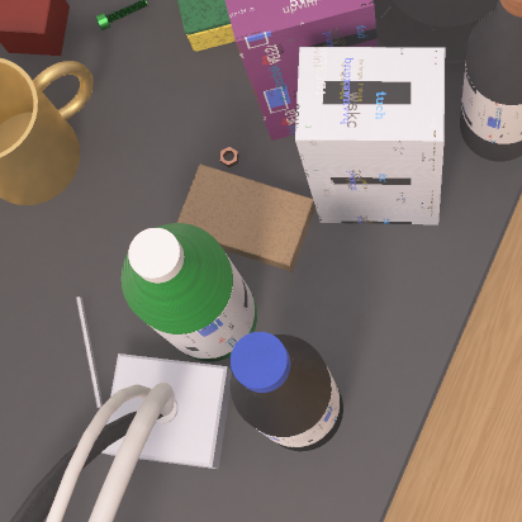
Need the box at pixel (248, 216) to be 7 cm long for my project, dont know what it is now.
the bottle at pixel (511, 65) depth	70.4 cm
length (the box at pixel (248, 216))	9.3 cm
